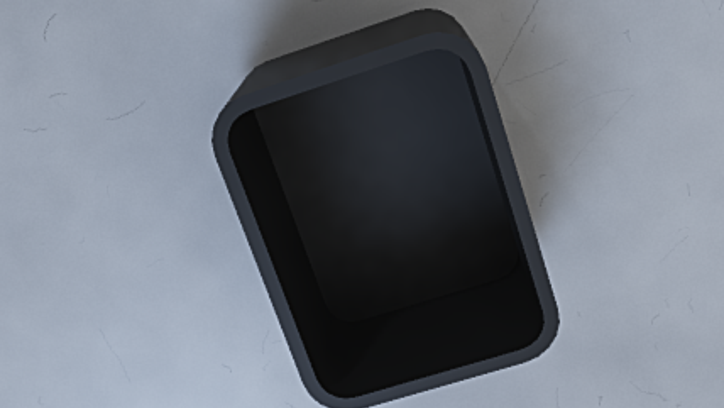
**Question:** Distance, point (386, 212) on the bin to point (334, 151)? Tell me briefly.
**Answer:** It's about 29 millimetres.

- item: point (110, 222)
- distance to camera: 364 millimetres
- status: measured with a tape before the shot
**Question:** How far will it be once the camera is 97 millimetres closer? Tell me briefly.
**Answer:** Going by the figure you gave, it's 267 millimetres.

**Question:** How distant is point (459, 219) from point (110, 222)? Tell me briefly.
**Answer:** It comes to 126 millimetres.

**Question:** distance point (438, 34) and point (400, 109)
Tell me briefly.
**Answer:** Straight line: 69 millimetres.

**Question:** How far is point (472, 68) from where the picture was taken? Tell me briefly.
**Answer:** 283 millimetres.

